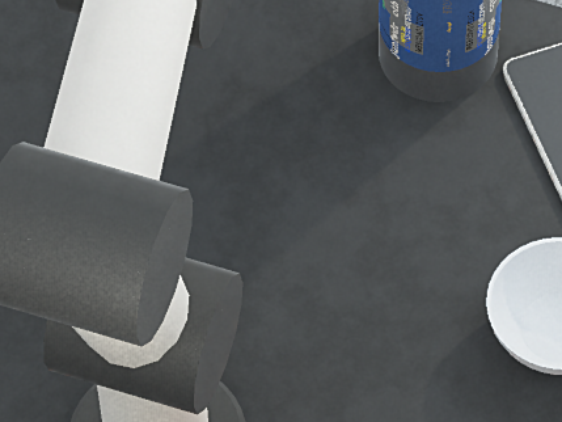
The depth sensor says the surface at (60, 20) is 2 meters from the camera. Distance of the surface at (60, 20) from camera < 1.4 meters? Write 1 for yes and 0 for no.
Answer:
0
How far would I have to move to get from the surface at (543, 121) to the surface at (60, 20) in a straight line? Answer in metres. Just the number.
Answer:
0.3
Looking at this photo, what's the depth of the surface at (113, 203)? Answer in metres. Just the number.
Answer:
1.5
